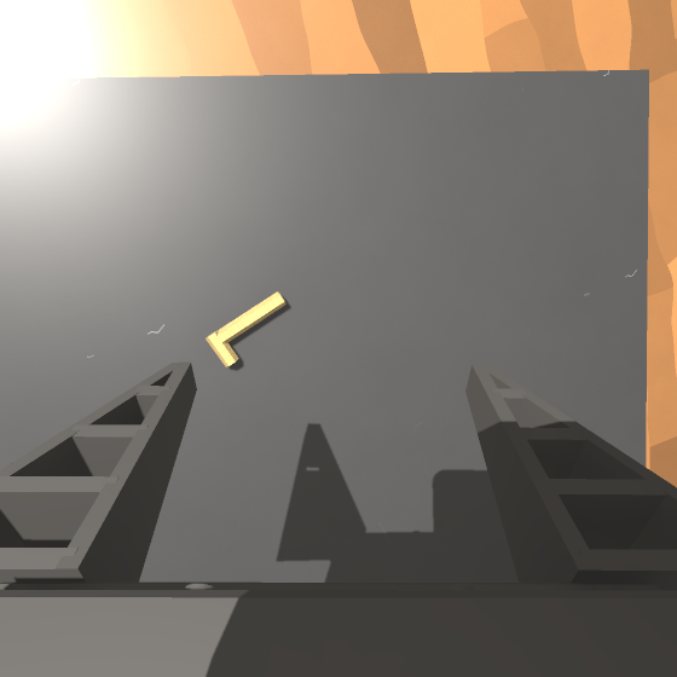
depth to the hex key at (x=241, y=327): 7 inches
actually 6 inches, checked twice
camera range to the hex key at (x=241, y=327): 6 inches
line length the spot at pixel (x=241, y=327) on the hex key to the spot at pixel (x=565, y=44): 6 inches
